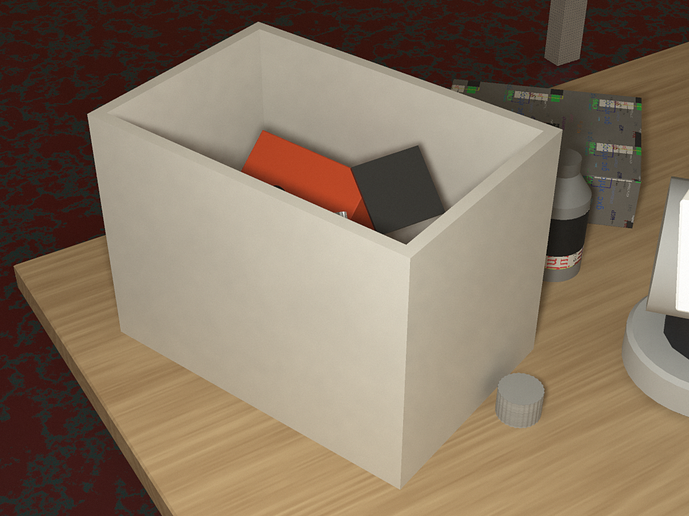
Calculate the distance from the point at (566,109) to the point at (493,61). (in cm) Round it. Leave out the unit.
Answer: 207
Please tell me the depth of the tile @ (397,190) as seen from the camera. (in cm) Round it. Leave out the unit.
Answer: 88
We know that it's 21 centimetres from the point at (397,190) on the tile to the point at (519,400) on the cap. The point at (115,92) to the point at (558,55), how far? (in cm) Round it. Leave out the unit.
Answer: 131
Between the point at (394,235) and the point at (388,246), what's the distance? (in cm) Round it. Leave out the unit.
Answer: 30
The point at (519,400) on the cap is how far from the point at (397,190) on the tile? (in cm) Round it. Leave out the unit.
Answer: 21
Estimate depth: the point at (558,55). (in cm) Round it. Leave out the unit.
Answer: 345
